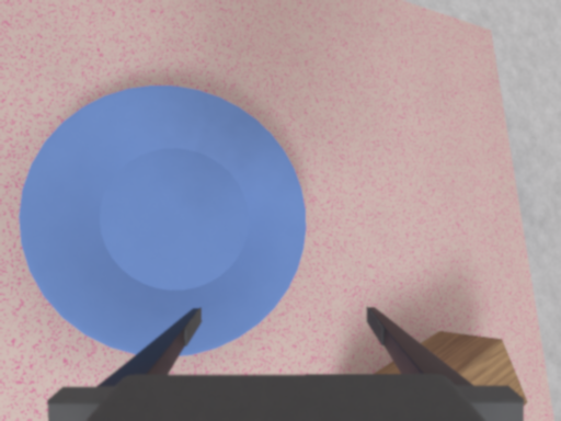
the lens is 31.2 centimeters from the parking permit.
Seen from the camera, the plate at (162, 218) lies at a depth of 21.6 centimeters.
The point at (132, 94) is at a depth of 20.9 centimeters.
